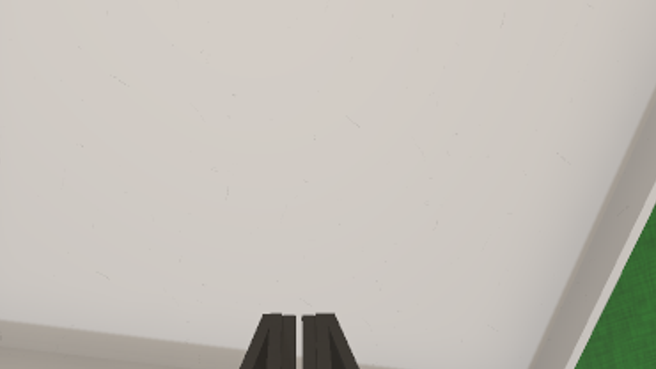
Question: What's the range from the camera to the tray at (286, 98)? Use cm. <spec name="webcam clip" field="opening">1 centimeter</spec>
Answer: 24.6 centimeters

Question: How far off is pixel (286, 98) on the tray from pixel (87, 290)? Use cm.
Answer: 13.1 centimeters

